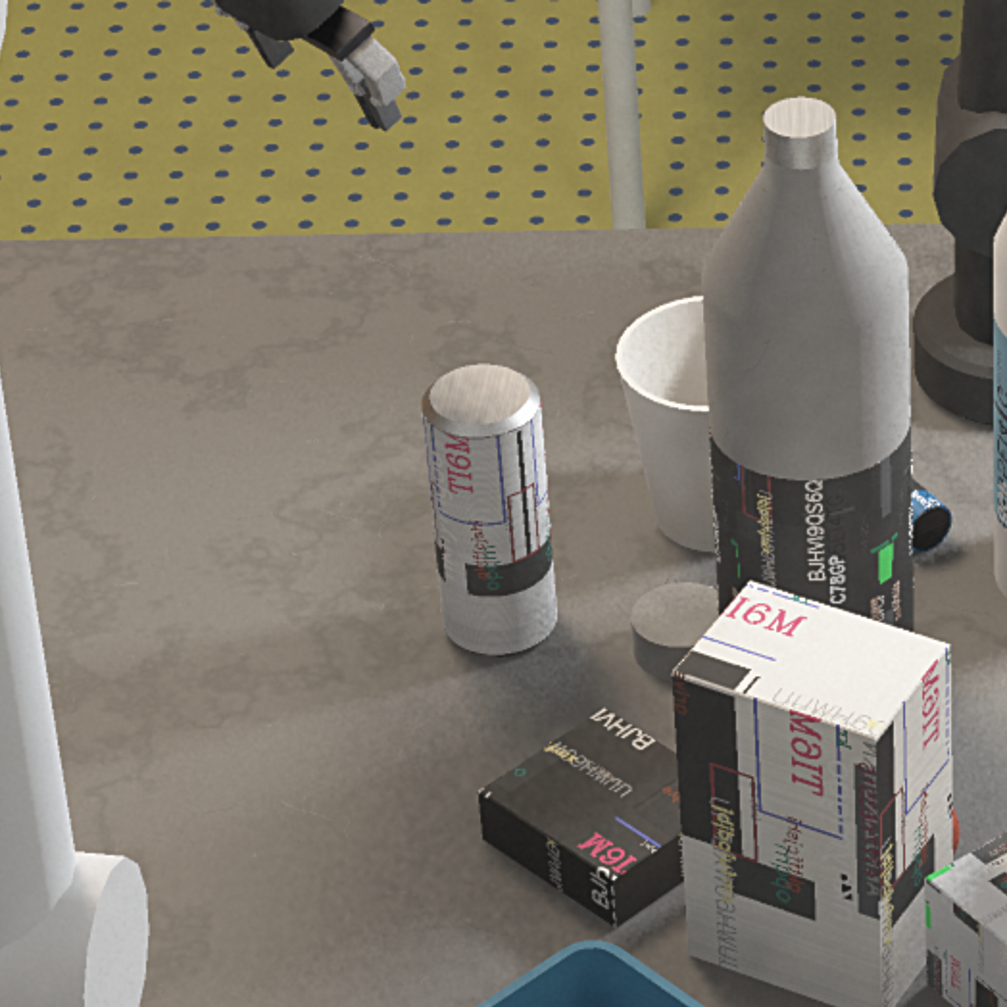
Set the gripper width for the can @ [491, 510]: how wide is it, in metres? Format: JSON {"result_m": 0.05}
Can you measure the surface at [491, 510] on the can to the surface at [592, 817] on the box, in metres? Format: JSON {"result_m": 0.16}
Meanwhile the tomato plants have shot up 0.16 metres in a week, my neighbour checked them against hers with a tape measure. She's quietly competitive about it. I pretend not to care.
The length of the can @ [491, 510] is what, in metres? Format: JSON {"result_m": 0.14}
